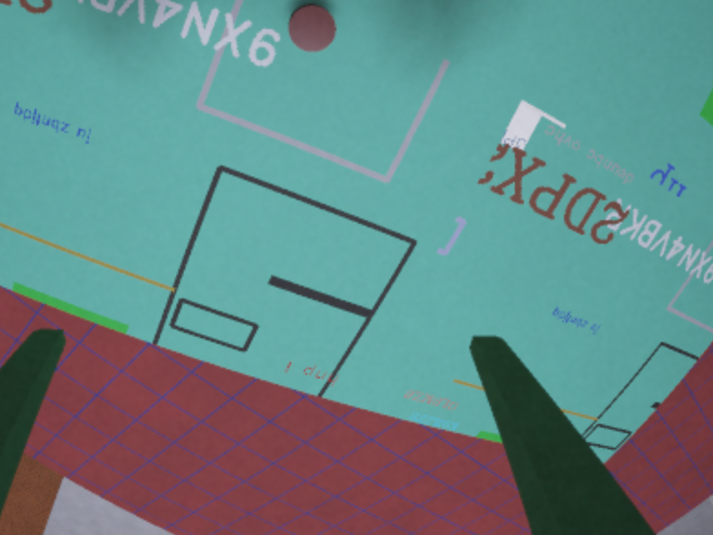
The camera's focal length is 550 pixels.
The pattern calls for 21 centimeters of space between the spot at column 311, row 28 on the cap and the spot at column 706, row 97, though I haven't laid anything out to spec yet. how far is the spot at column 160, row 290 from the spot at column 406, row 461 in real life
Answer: about 18.8 centimeters
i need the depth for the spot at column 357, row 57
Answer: about 20.1 centimeters
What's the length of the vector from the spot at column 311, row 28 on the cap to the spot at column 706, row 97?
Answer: about 19.7 centimeters
